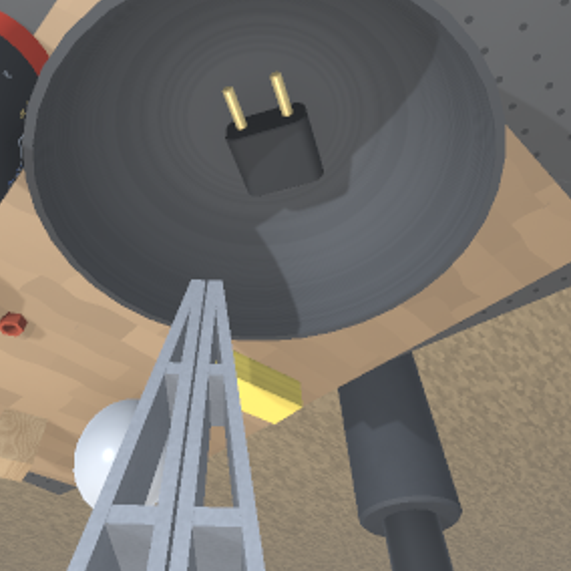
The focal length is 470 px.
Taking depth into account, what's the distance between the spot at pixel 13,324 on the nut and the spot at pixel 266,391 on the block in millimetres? 156
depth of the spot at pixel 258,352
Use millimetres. 319
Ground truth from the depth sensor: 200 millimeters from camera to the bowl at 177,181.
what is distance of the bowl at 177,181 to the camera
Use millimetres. 200
